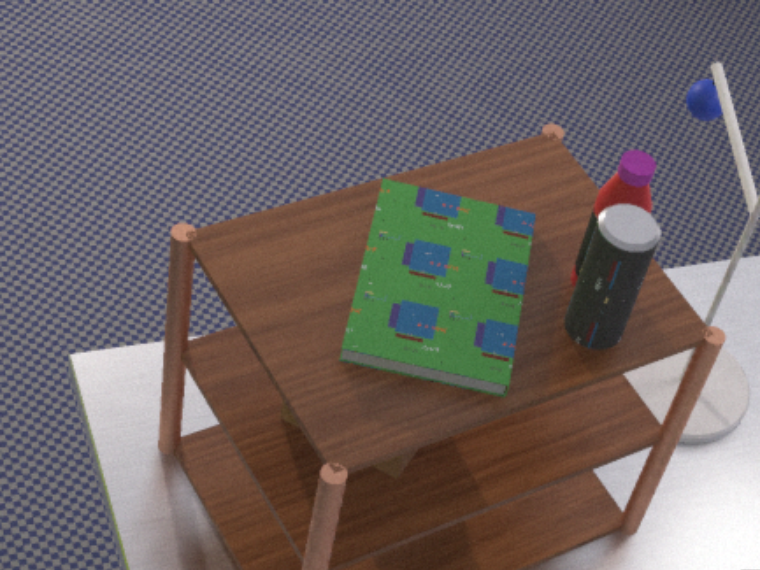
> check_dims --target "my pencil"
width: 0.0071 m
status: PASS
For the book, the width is 0.14 m.
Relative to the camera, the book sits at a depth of 1.44 m.
